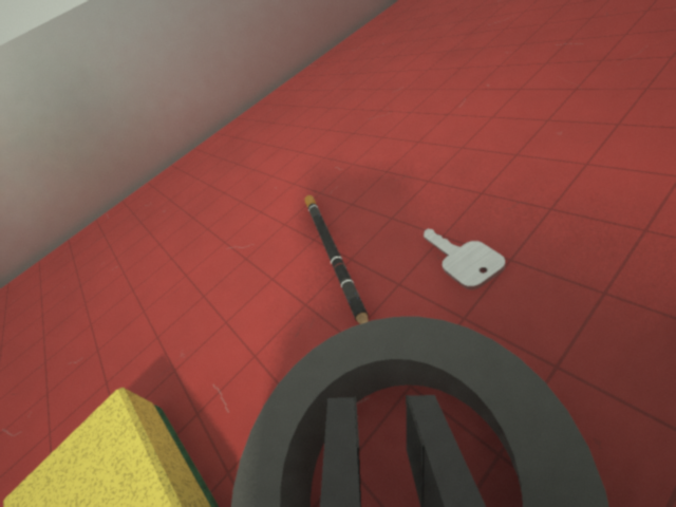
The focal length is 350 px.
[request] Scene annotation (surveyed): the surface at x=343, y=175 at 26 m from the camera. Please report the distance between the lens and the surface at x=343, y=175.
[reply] About 0.291 m, going by the photo. Is 26 m a typo?
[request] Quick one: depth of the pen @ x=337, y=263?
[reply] ~0.21 m
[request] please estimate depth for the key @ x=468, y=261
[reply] ~0.179 m
